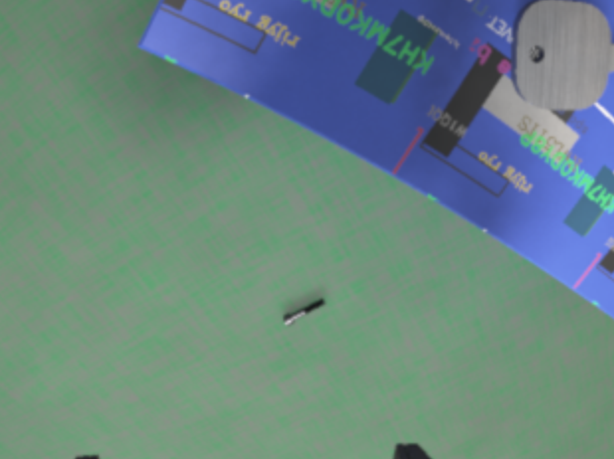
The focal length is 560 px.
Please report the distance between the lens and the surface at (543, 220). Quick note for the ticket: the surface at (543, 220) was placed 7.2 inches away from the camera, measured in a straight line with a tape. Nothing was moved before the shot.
7.2 inches.
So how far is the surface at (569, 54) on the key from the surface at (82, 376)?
11.5 inches.
